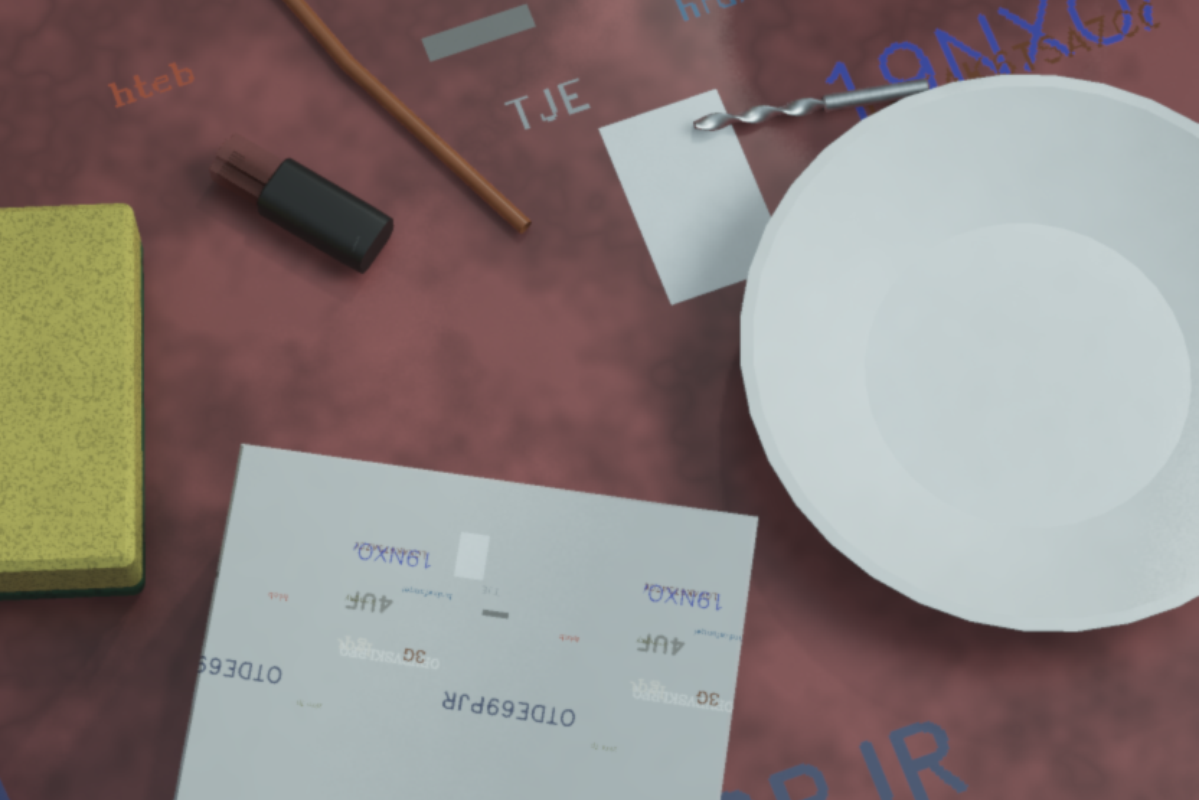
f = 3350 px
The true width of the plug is 0.016 metres.
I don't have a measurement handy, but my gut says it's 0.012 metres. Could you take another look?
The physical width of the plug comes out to 0.016 metres.
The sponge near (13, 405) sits 0.785 metres from the camera.
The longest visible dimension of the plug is 0.048 metres.
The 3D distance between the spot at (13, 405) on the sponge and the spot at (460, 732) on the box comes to 0.136 metres.
